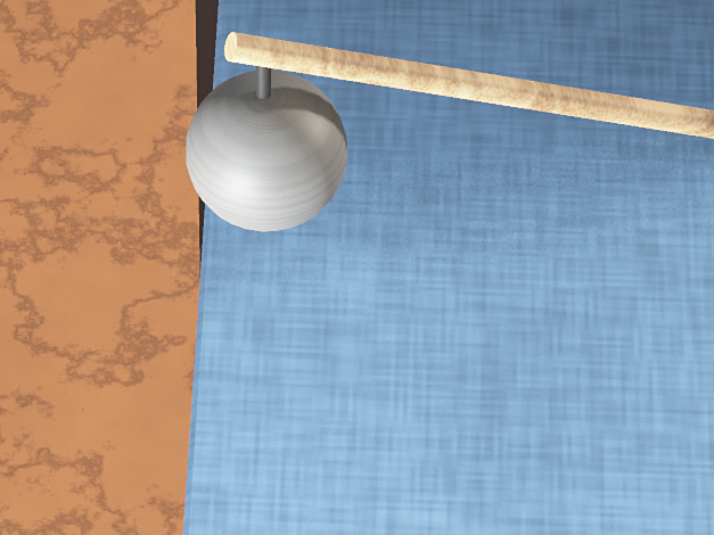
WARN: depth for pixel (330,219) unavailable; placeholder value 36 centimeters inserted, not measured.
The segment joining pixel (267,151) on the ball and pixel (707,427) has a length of 44 centimeters.
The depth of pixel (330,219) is 151 centimeters.
